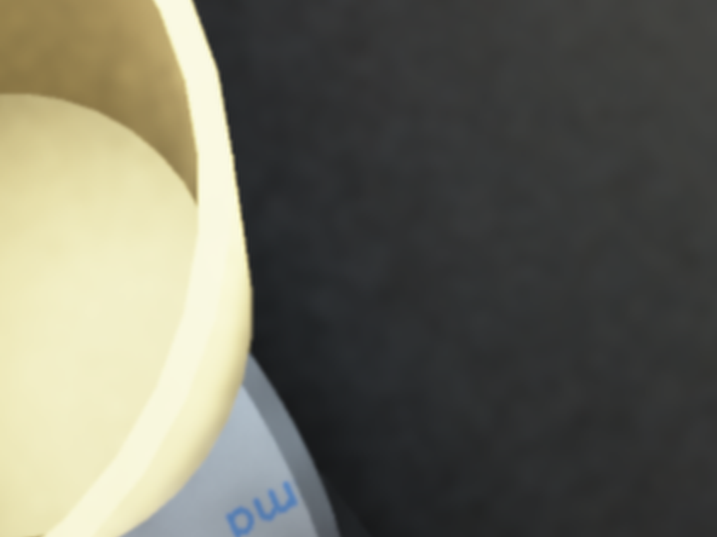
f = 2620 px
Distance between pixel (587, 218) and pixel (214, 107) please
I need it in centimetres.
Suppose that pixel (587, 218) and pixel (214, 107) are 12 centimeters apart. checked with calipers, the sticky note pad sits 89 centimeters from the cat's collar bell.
I get 12 centimeters.
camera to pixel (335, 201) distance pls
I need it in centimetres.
The depth is 44 centimeters.
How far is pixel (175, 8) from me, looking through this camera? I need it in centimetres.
Depth: 25 centimeters.
